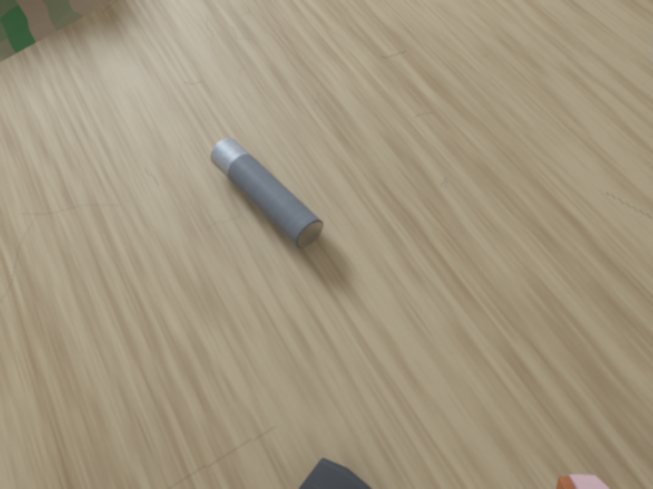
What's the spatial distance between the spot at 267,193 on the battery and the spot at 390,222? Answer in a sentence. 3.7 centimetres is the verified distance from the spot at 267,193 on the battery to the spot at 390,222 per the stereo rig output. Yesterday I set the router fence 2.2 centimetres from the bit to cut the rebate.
Taking depth into account, the spot at 267,193 on the battery and the spot at 390,222 are 3.7 centimetres apart.

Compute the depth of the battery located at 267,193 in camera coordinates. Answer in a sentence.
The distance between the lens and the battery located at 267,193 is 16.8 centimetres.

